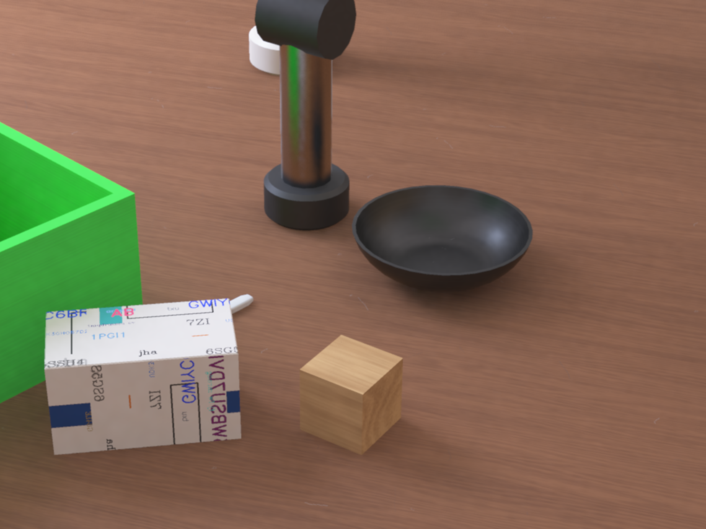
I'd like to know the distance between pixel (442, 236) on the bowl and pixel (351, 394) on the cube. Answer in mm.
298 mm
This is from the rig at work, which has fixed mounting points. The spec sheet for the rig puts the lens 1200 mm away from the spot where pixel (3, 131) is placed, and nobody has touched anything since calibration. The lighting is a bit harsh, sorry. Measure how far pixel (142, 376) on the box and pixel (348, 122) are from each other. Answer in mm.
540 mm
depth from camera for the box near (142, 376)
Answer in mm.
1020 mm
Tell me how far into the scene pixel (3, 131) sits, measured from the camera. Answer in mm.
1200 mm
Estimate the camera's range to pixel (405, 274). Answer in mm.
1188 mm
